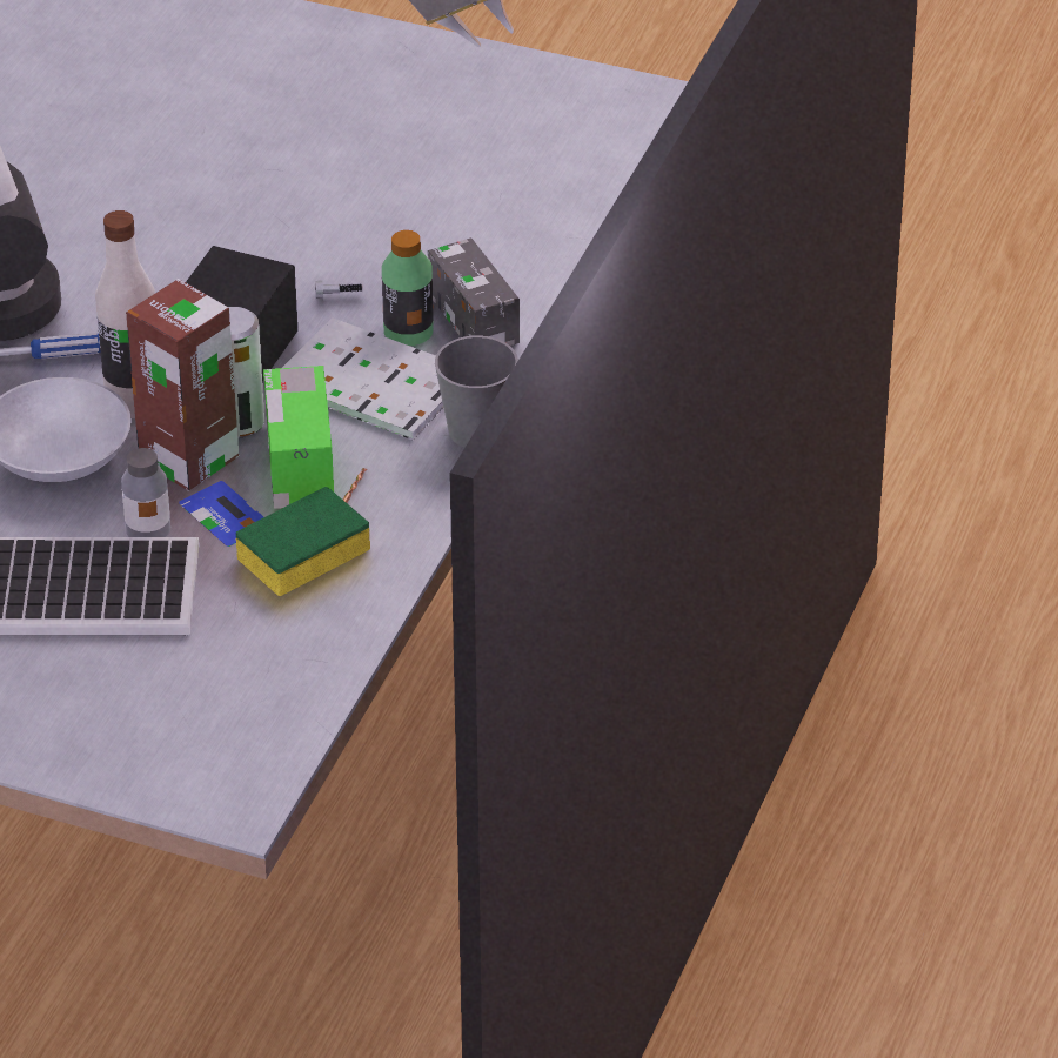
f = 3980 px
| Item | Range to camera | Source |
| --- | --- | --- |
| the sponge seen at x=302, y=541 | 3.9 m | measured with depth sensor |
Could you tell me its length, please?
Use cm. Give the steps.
Depth = 390.0 cm (your figure)
Endpoints: (248, 568), (358, 512)
Size in pixels = sqrt((358 - 248)^2 + (568 - 512)^2) = 123 px
True size = depth * size in pixels / focal length = 390.0 * 123 / 3980 = 12.1 cm
